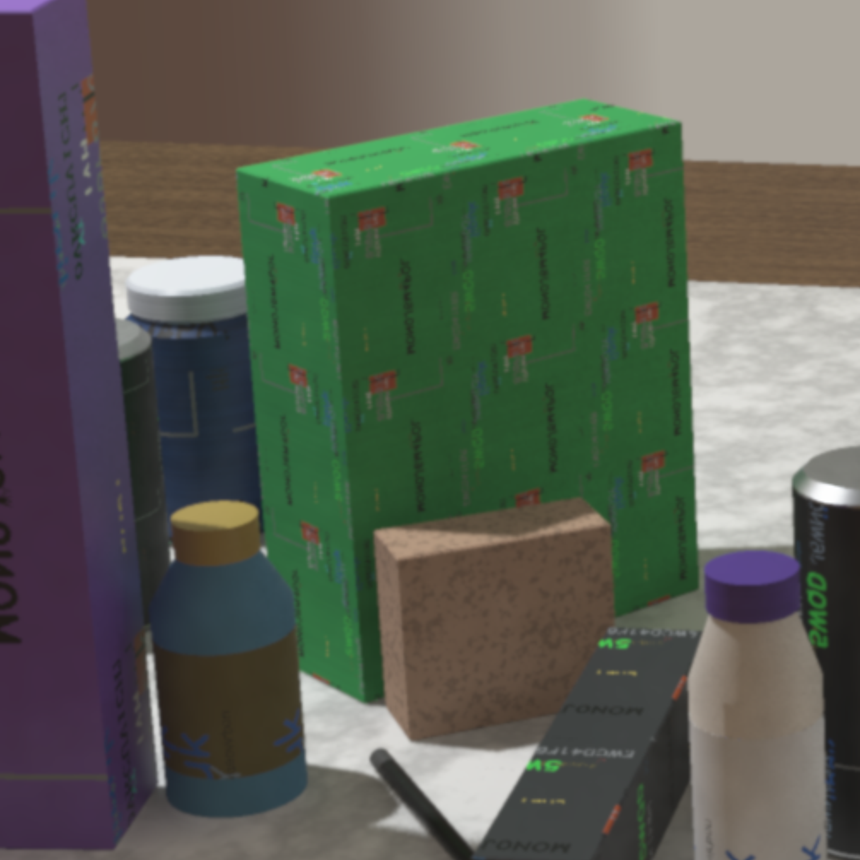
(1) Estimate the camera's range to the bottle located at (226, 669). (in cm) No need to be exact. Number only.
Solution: 105
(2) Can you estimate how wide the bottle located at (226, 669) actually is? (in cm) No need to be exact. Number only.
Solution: 5
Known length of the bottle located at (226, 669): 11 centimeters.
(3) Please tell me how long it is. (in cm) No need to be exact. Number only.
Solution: 11
